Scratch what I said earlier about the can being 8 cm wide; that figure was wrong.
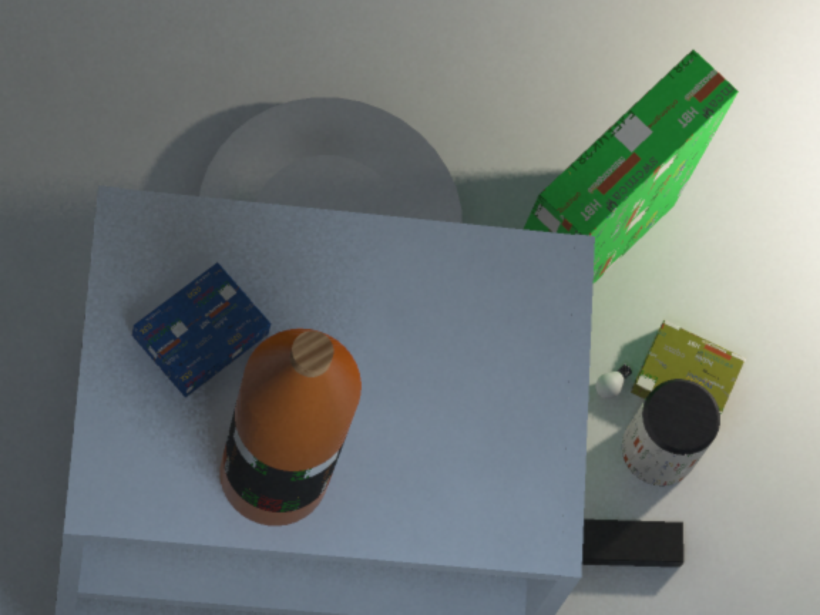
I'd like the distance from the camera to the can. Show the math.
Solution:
True size ≈ 7.2 cm
Edge pixels: (638, 410), (703, 454)
Apparent size = √((703 - 638)² + (454 - 410)²) = 78 px
Focal length ≈ 3190 px
Distance from the camera = focal length × true size / apparent size = 3190 × 7.2 / 78 = 294.5 cm
